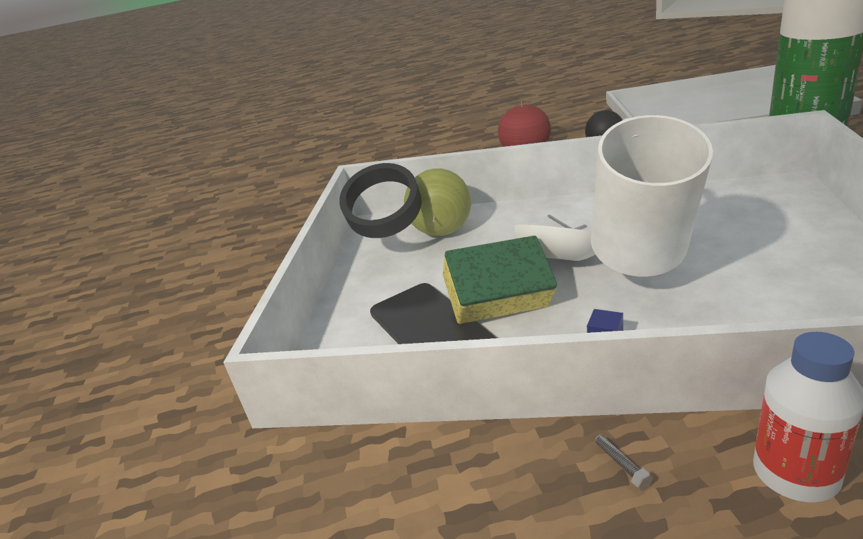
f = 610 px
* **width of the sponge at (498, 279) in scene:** 7 cm
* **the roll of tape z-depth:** 73 cm
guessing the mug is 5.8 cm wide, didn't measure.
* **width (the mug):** 8.6 cm
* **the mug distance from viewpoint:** 50 cm
